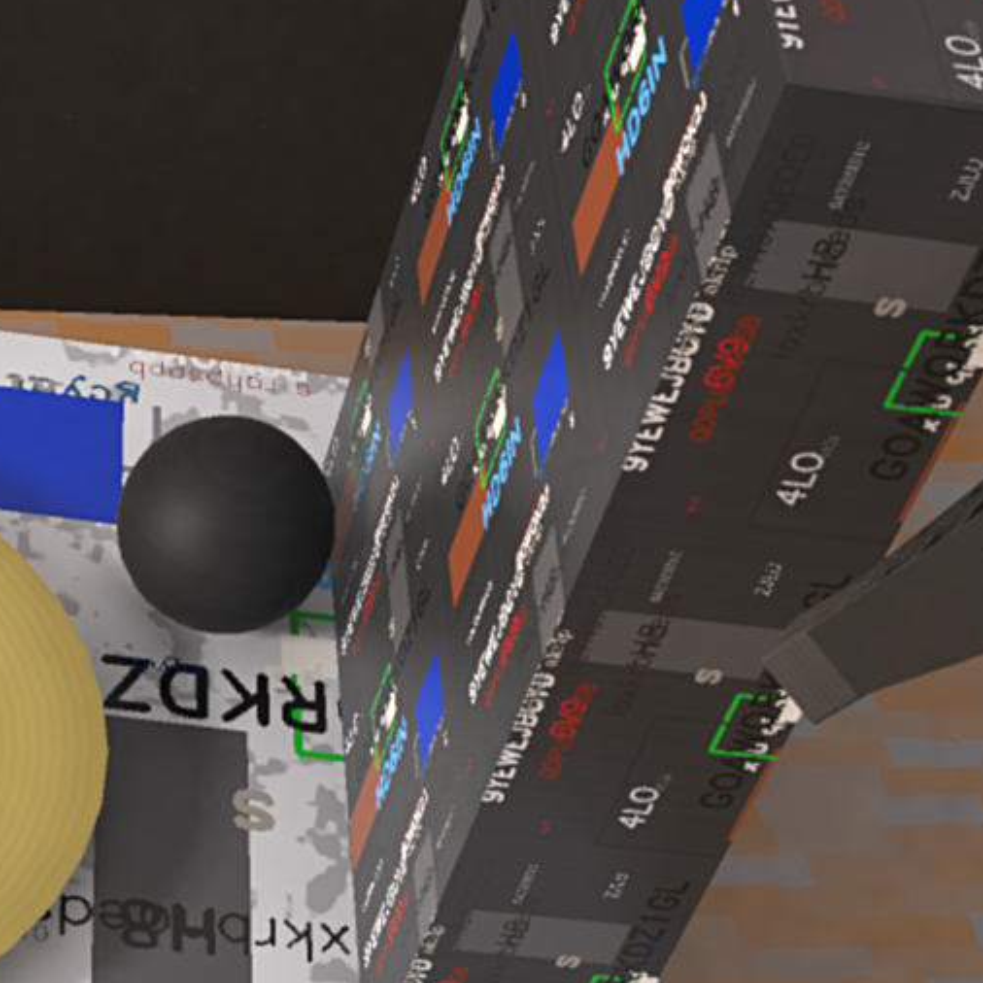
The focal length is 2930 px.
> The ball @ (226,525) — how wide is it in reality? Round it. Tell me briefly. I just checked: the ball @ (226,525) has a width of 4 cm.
4 cm wide.
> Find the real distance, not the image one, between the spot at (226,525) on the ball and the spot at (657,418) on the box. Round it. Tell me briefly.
It comes to 16 cm.
